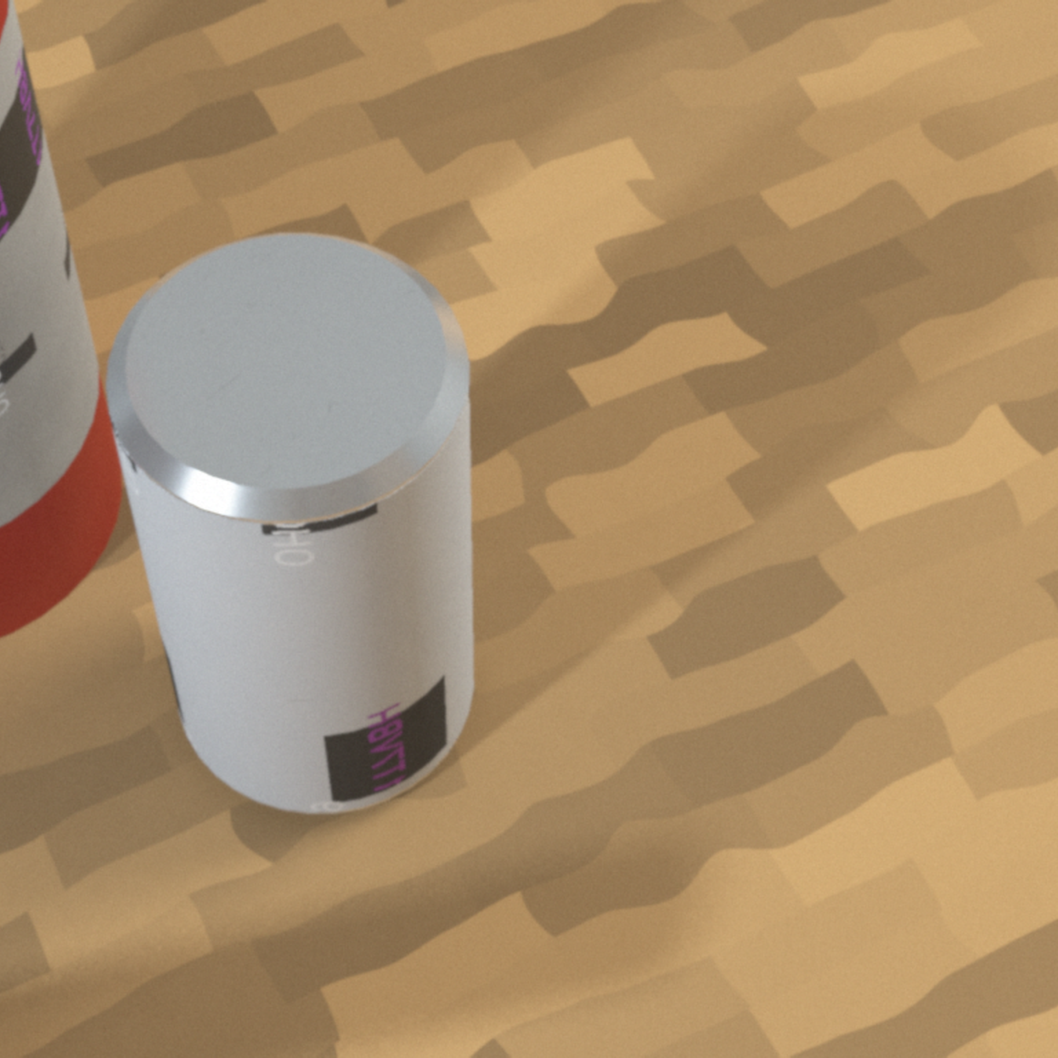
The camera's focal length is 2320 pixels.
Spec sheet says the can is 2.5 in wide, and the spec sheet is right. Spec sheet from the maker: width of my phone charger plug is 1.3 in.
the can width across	2.5 in.
